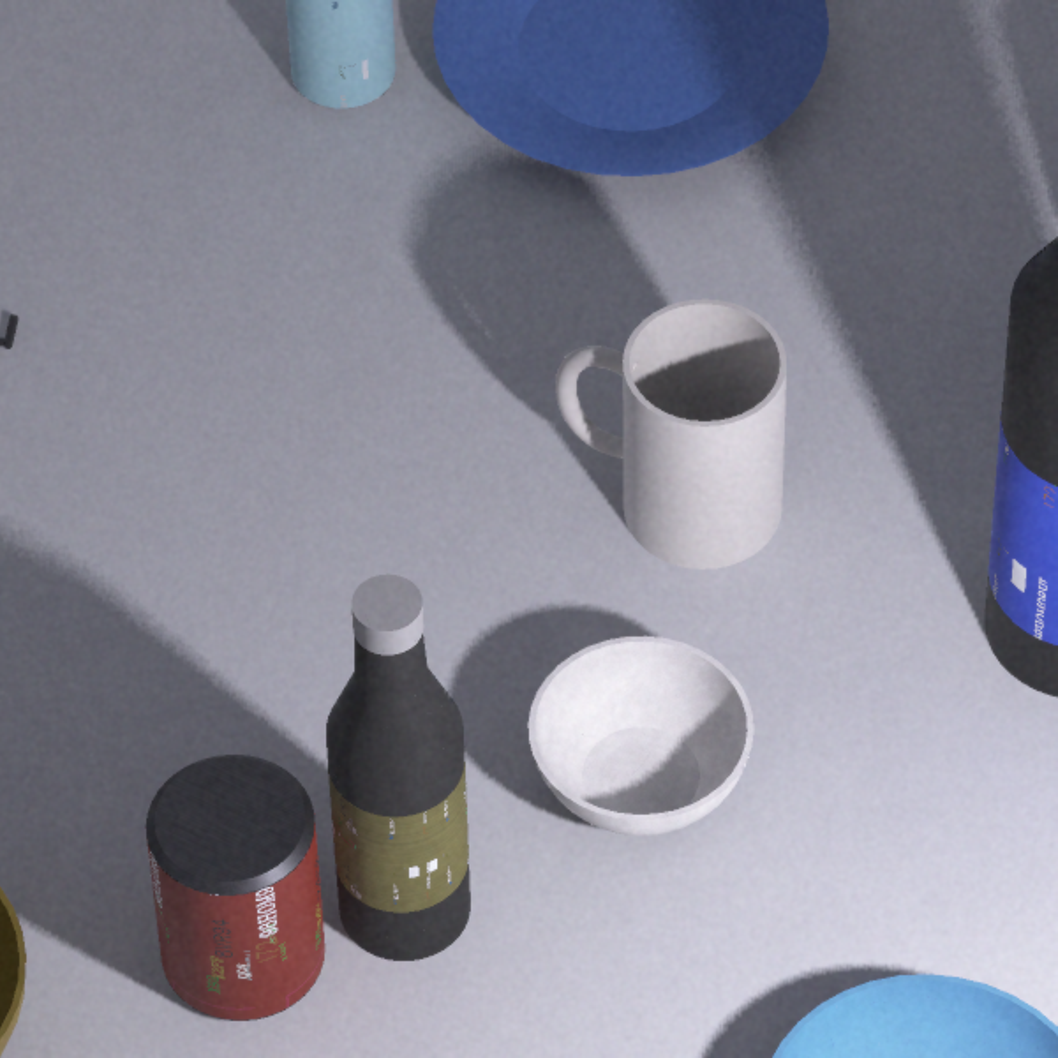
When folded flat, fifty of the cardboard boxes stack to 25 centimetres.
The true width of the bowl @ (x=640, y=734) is 10 centimetres.
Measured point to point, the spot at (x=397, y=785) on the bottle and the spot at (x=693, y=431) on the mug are 26 centimetres apart.
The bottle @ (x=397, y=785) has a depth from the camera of 246 centimetres.
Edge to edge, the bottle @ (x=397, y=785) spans 6 centimetres.
